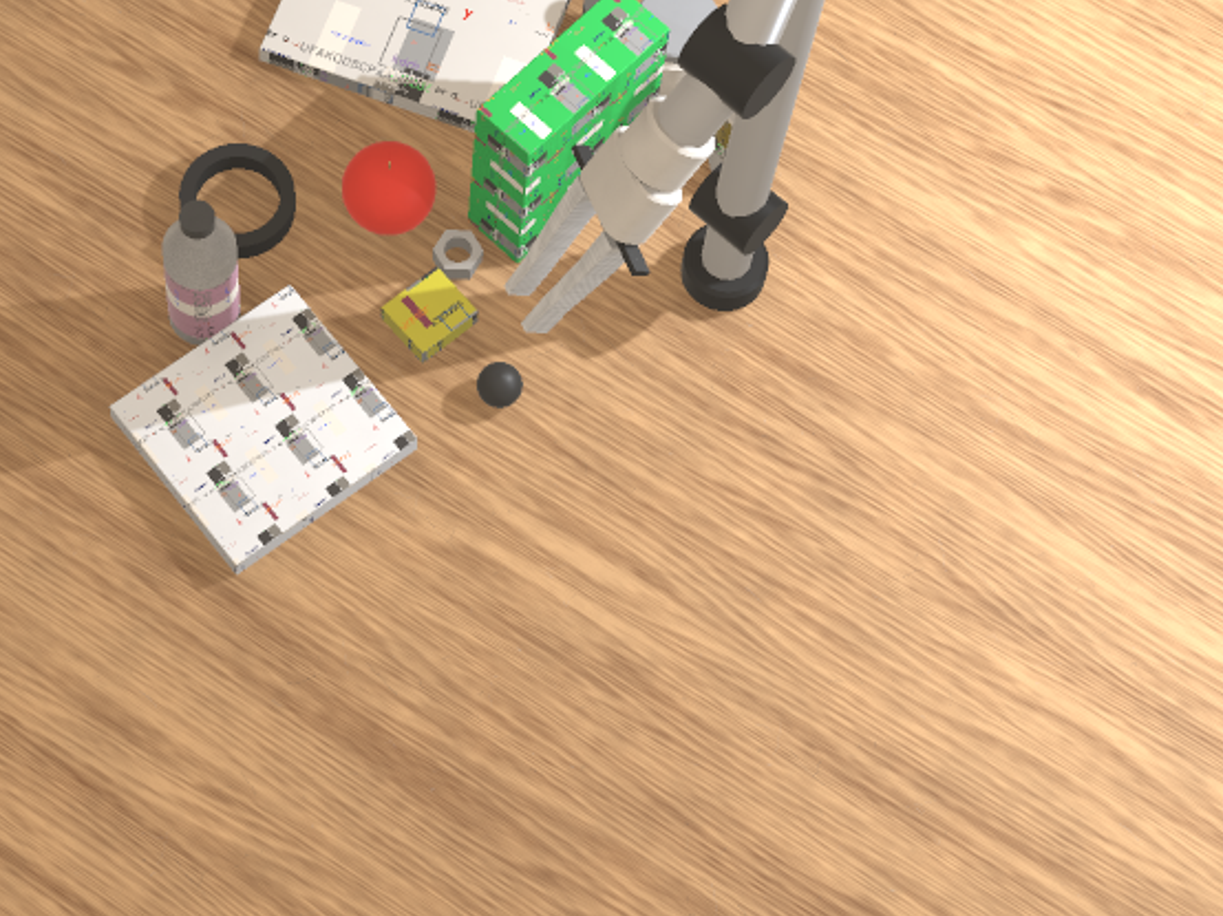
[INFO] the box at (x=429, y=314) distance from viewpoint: 10.1 feet
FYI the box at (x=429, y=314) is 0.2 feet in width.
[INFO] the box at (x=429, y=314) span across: 0.2 feet
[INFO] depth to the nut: 9.4 feet
